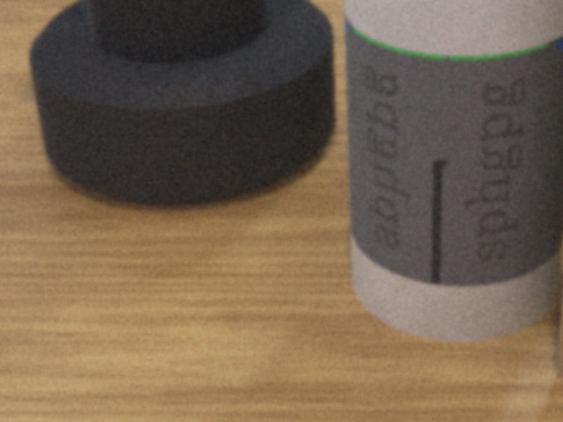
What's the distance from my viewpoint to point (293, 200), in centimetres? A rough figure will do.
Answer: About 31cm.
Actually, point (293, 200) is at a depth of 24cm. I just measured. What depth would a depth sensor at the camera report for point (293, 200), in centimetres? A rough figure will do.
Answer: 24cm.
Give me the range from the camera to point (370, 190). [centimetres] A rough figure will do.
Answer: About 19cm.
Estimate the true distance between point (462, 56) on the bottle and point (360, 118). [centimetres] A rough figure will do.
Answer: About 2cm.
